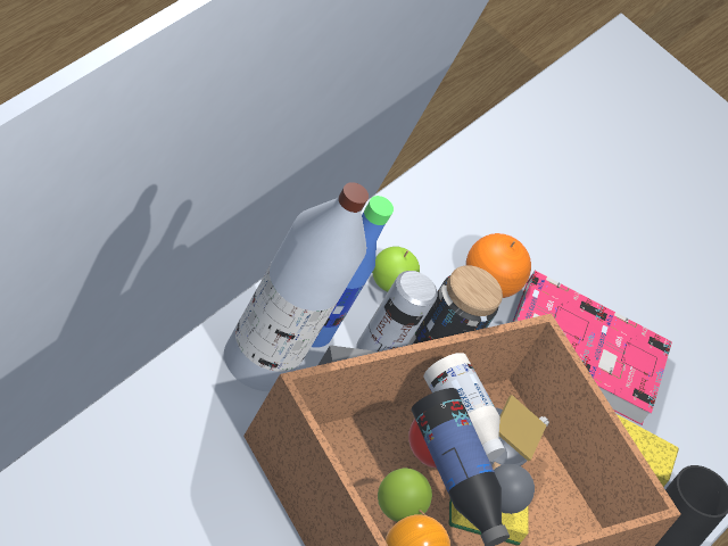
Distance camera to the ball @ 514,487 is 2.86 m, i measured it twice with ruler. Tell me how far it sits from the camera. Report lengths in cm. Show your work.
Depth ~ 286.0 cm (from the question)
So the depth is 286.0 cm.
